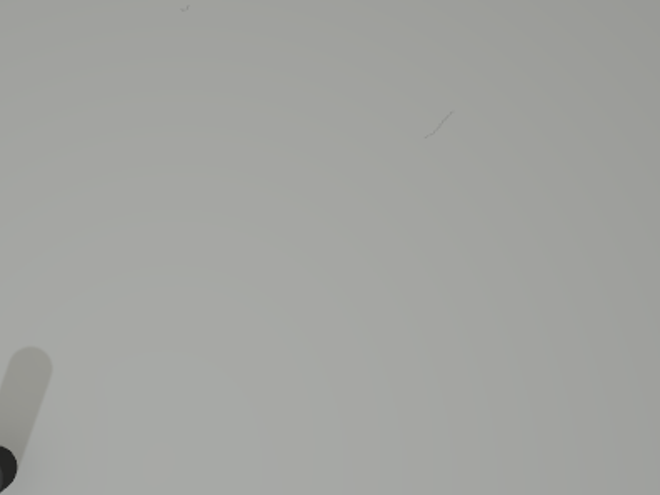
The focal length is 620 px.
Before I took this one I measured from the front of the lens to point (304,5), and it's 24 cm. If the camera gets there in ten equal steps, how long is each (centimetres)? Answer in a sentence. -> Going by the figure you gave, it's 2.4 cm.
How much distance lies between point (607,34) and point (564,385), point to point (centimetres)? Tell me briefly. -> Straight line: 13.2 cm.
